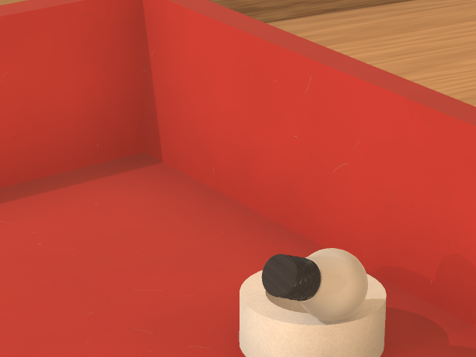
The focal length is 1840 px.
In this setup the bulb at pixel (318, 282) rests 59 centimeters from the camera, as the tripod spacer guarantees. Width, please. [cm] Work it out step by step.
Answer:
Distance from the camera: about 59.0 cm, as given
Edge pixels: (302, 306), (331, 248)
Size in pixels = sqrt((331 - 302)^2 + (306 - 248)^2) = 65 px
True size = distance from the camera * size in pixels / focal length = 59.0 * 65 / 1840 = 2.1 cm
